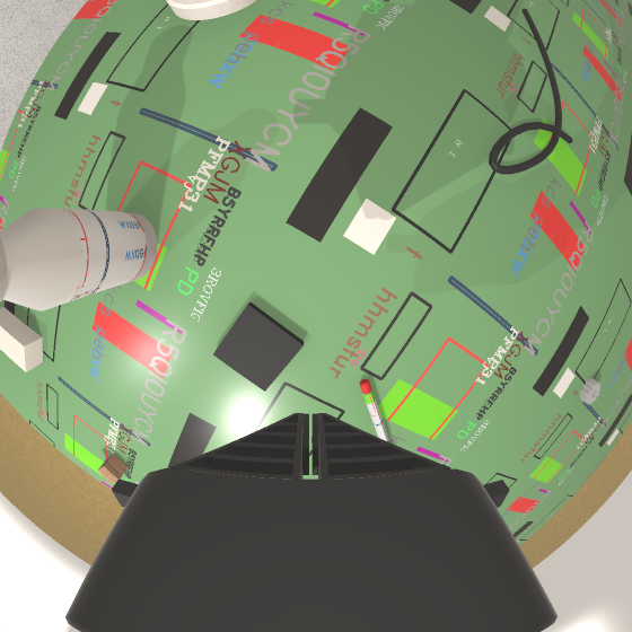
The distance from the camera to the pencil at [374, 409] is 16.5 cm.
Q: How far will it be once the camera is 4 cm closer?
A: 12.5 cm.
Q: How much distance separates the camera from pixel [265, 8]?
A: Roughly 10.2 cm.
